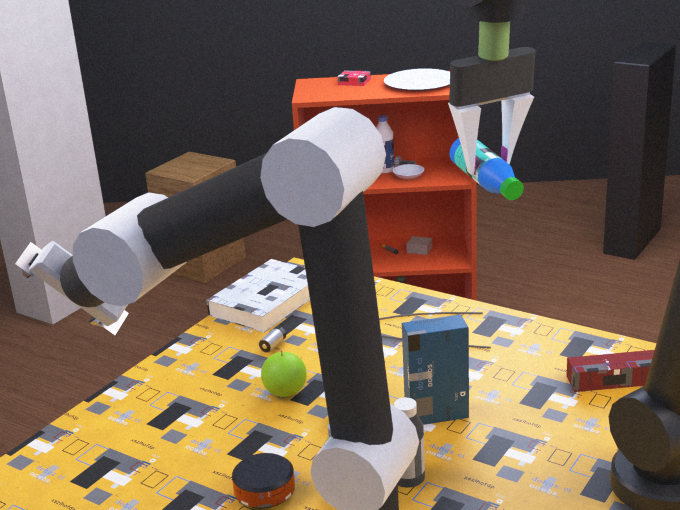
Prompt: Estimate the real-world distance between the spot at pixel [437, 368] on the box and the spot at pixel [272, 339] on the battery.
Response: 0.36 metres

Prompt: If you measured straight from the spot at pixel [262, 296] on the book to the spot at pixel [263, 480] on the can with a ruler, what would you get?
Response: 0.54 metres

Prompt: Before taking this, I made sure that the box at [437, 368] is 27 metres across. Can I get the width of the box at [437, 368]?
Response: It looks closer to 0.1 metres, so I'd double-check that 27 metres.

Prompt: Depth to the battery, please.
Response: 1.75 metres

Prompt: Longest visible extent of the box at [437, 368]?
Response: 0.16 metres

